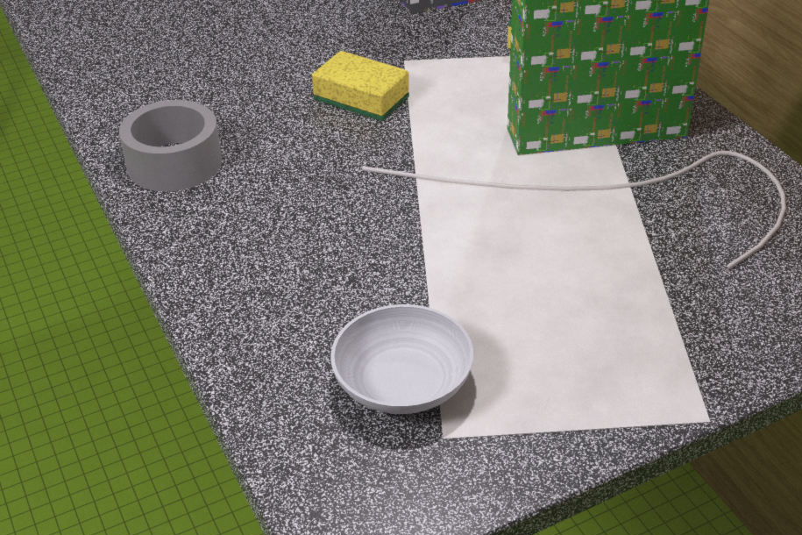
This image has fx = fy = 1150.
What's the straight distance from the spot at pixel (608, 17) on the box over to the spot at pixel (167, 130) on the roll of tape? About 484 millimeters.
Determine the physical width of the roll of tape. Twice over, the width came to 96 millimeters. 96 millimeters.
